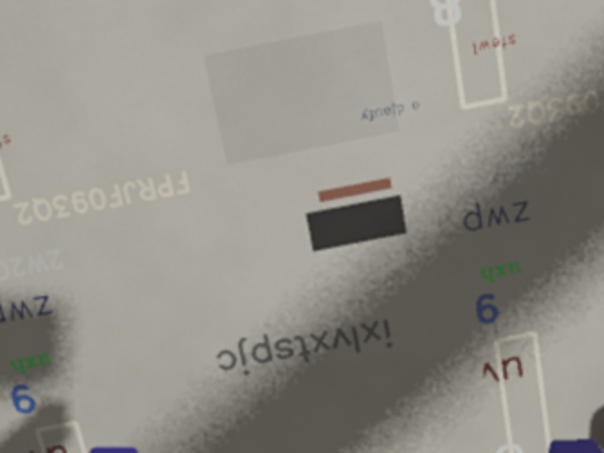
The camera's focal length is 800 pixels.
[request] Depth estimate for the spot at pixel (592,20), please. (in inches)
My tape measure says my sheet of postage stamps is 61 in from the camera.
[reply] approximately 9.3 in
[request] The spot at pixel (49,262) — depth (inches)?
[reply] approximately 9.9 in
